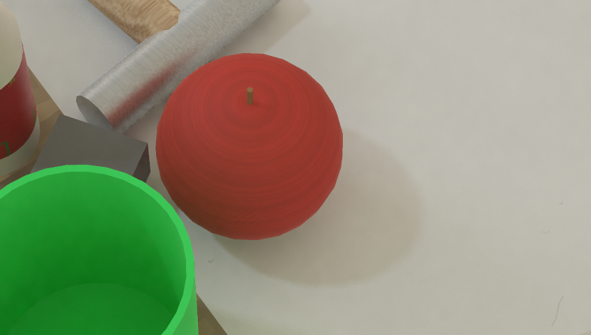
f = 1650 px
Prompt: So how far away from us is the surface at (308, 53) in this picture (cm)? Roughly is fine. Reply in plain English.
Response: The range from the camera to the surface at (308, 53) is 79 cm.

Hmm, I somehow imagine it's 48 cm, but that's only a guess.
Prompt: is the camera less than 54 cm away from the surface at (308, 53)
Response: No

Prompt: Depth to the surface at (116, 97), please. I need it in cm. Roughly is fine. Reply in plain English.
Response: The distance between the lens and the surface at (116, 97) is 74 cm.

